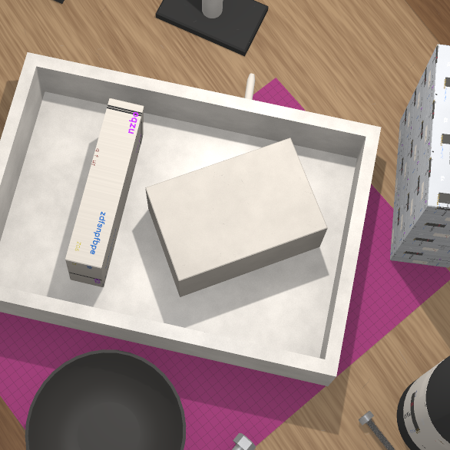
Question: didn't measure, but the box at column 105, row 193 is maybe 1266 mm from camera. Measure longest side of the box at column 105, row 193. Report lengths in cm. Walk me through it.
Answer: Distance from the camera: about 114.7 cm
Endpoints: (82, 282), (128, 102)
Apparent span = sqrt((128 - 82)^2 + (282 - 102)^2) = 186 px
Focal length: about 1130 px
Real span = distance from the camera * apparent span / focal length = 114.7 * 186 / 1130 = 18.9 cm
